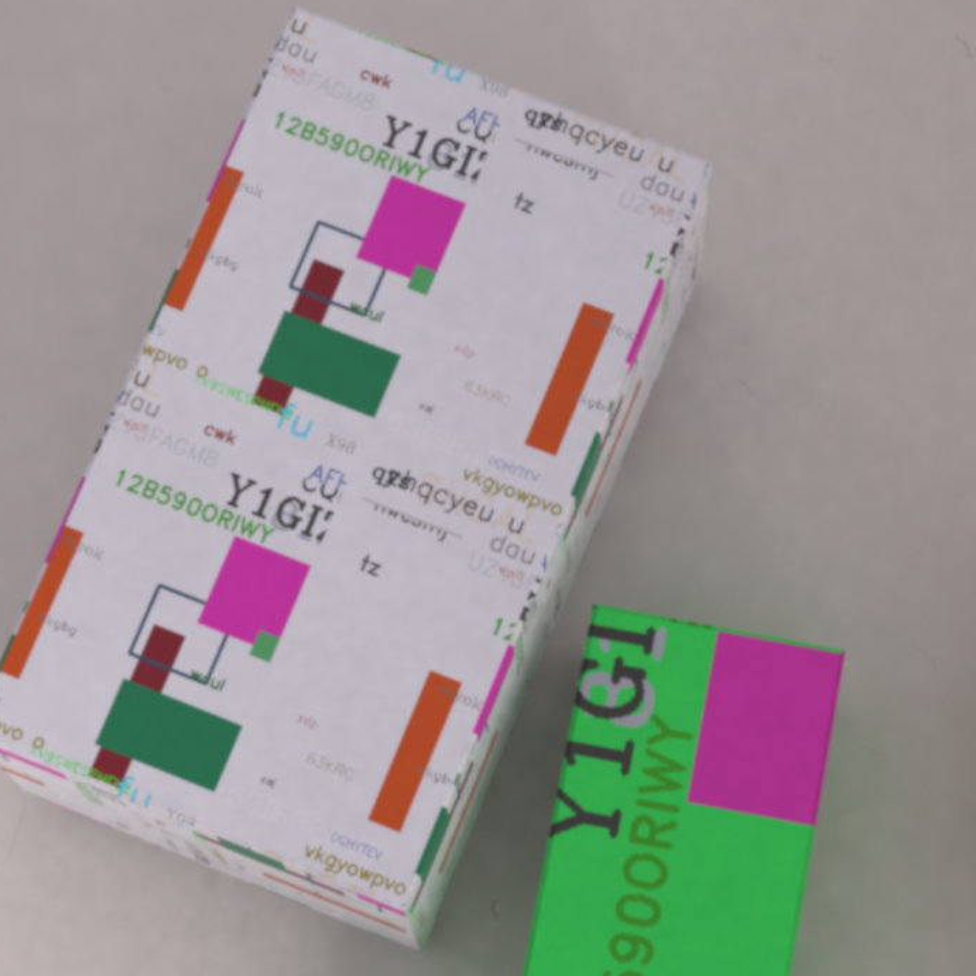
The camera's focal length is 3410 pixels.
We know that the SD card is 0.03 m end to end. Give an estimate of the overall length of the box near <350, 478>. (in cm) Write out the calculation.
Distance ~ 55.7 cm
Edges: (188, 858), (505, 84)
Apparent size = sqrt((505 - 188)**2 + (858 - 84)**2) = 836 px
Physical size = distance * apparent size / focal length = 55.7 * 836 / 3410 = 13.7 cm
